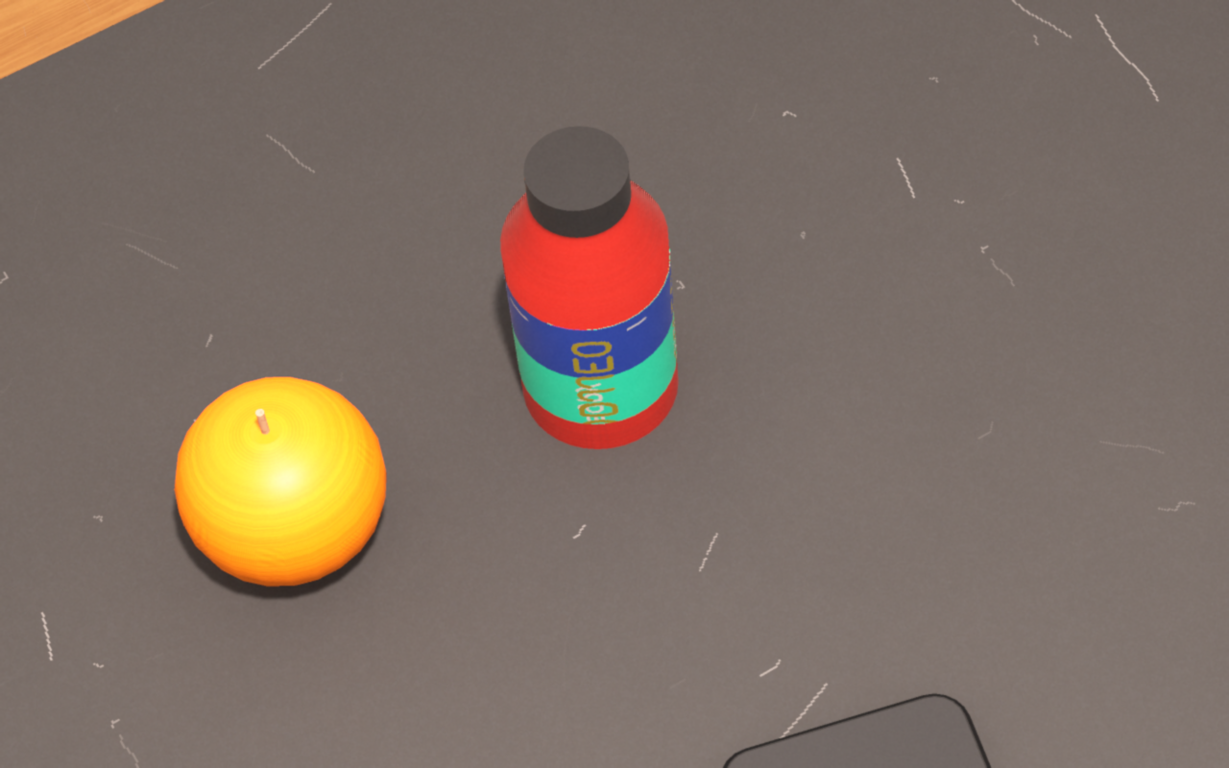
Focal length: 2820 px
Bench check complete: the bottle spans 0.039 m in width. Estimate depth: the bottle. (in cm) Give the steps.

Physical size ≈ 3.9 cm (from the question)
Opposite edges: (507, 294), (671, 280)
Size in pixels = √((671 - 507)² + (294 - 280)²) = 165 px
Depth = focal length × physical size / size in pixels = 2820 × 3.9 / 165 = 66.7 cm
